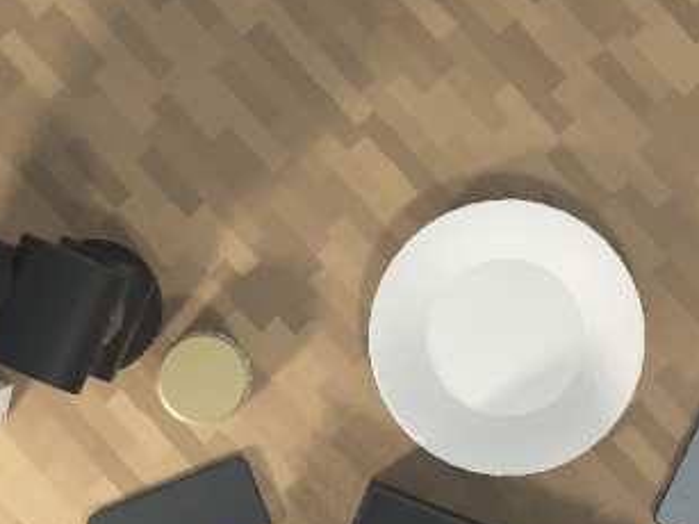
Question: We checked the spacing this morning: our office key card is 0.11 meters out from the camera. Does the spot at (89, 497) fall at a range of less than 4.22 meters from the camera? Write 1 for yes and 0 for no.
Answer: 1

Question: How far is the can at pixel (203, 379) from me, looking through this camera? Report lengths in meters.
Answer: 3.58 meters.

